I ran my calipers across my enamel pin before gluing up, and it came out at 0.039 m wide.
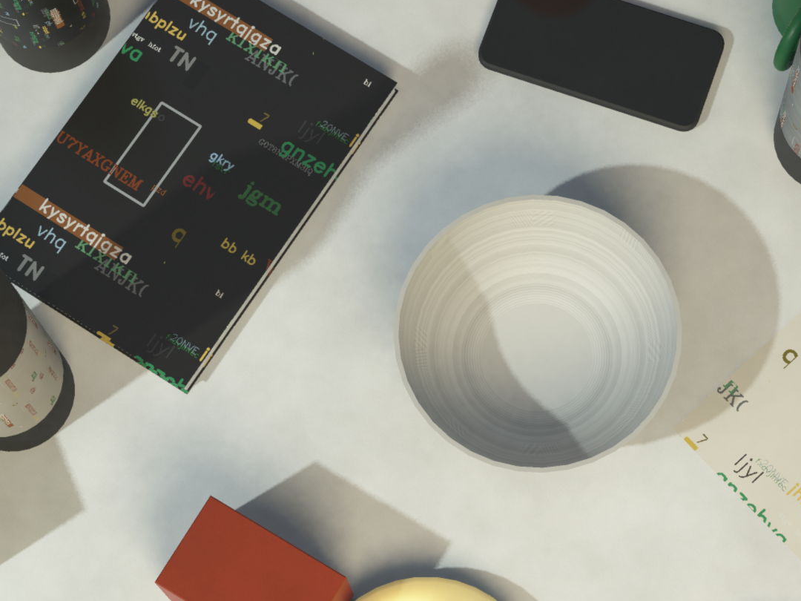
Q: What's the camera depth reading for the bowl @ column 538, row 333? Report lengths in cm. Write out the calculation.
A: Physical size ≈ 17.4 cm
Opposite edges: (394, 333), (681, 333)
Size in the image = 681 - 394 = 287 px
Focal length ≈ 2340 px
Distance from the camera = focal length * physical size / size in the image = 2340 * 17.4 / 287 = 141.9 cm
